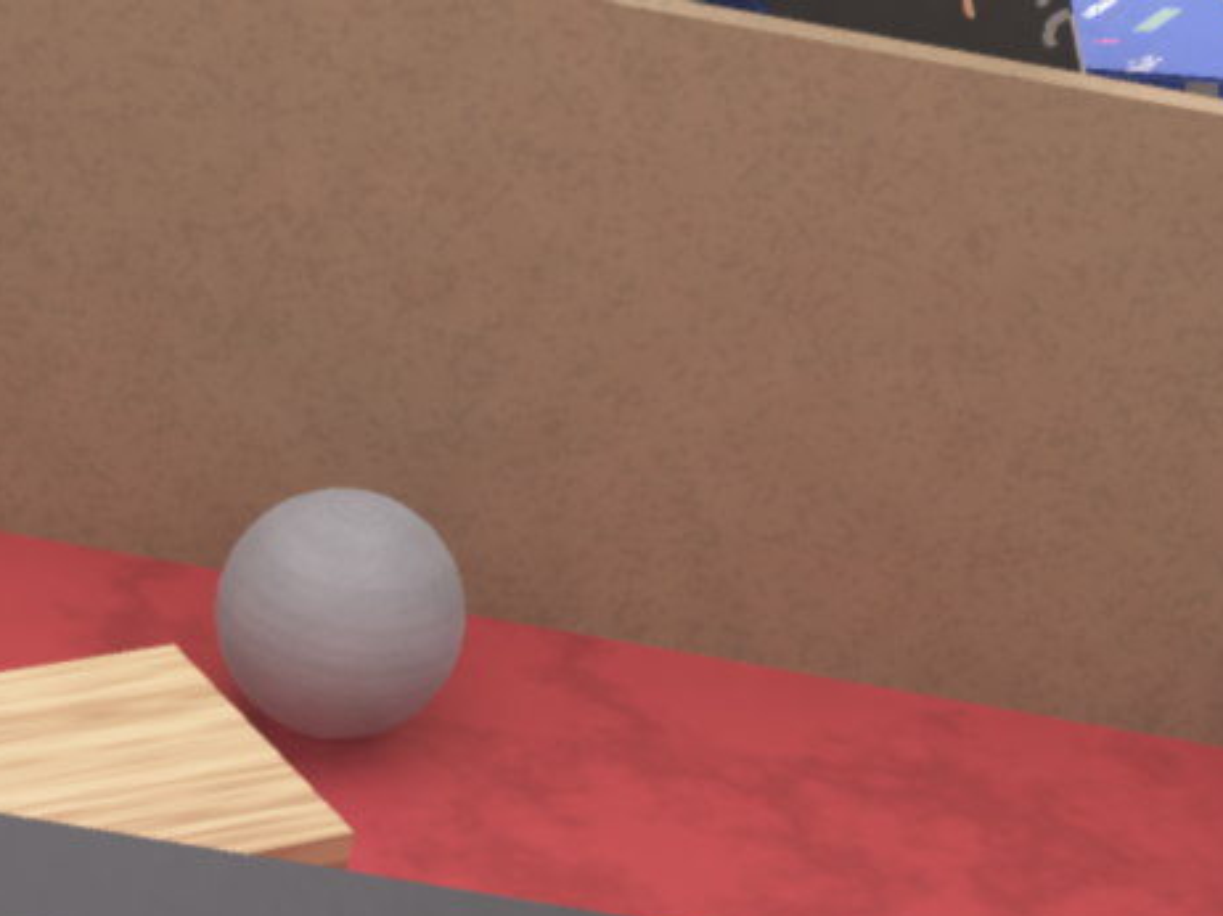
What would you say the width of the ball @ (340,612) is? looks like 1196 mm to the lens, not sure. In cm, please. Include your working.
Distance from the camera ≈ 72.6 cm
Opposite edges: (232, 559), (452, 669)
Span in pixels = √((452 - 232)² + (669 - 559)²) = 246 px
Focal length ≈ 4310 px
True span = distance from the camera × span in pixels / focal length = 72.6 × 246 / 4310 = 4.1 cm
